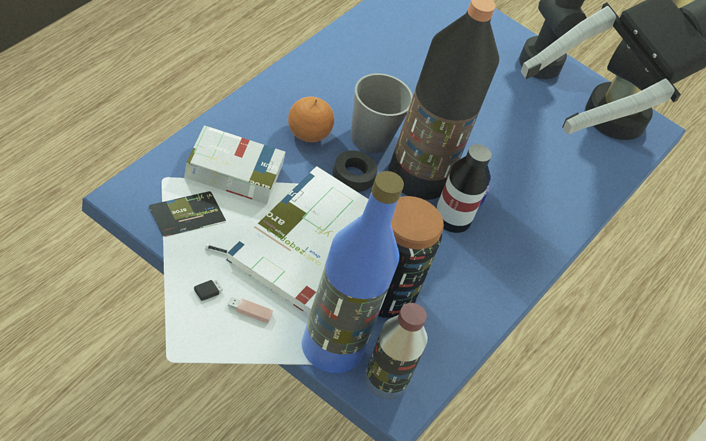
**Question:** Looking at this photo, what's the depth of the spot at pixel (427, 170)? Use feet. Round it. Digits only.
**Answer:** 5

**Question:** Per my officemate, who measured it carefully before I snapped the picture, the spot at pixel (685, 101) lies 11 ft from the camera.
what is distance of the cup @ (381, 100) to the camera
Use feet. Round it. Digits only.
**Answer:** 6

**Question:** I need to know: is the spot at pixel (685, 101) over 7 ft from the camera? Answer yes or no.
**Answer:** Yes

